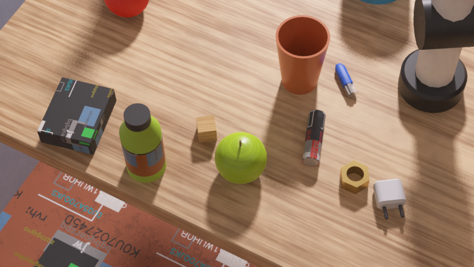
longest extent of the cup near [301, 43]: 10.1 cm
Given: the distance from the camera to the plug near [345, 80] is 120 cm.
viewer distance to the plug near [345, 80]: 120 cm
